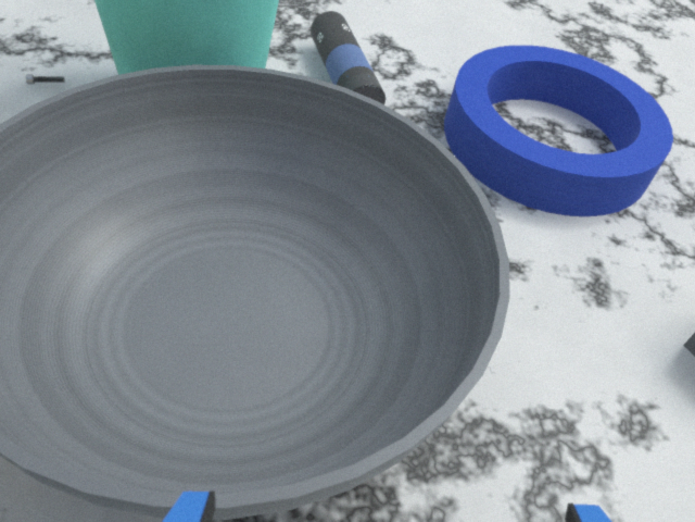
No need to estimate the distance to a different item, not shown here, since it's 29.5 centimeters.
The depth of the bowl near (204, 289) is 23.8 centimeters.
